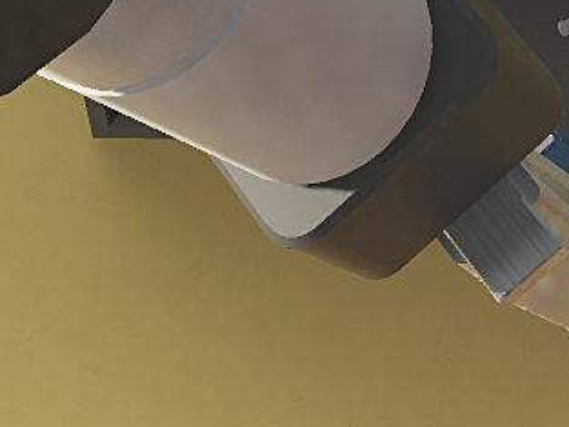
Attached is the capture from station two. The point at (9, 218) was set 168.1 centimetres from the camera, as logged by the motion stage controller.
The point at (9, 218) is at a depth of 168.1 centimetres.
